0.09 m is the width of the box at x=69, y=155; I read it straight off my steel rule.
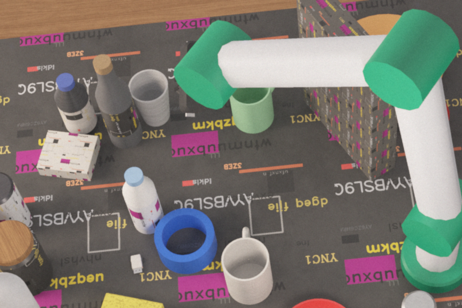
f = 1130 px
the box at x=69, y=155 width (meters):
0.09
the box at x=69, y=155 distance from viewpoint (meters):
1.83
